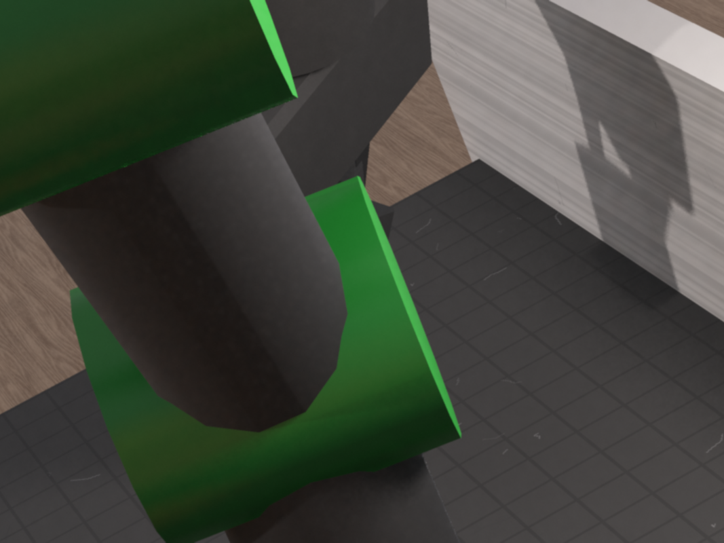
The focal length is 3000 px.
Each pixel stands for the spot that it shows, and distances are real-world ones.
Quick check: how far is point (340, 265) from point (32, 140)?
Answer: Approx. 16.9 cm
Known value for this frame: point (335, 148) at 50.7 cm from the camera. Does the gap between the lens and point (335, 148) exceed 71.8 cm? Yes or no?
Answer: No
